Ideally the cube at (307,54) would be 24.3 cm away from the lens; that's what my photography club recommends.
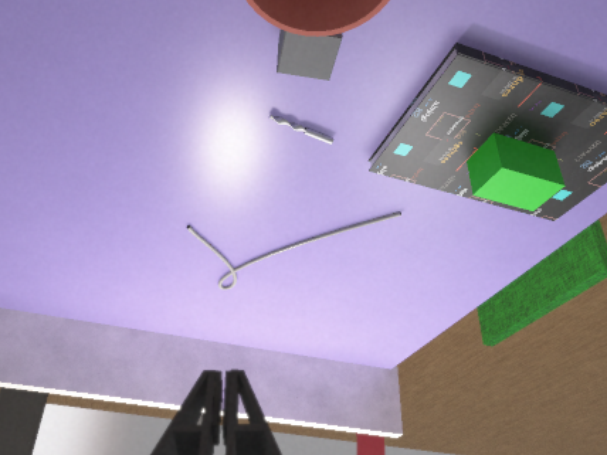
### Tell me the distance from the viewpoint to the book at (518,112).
It's 44.8 cm away.

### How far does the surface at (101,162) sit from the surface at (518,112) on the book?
I get 36.3 cm.

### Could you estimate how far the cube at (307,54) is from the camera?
The cube at (307,54) sits about 37.3 cm away.

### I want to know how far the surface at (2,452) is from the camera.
It's about 171 cm away.

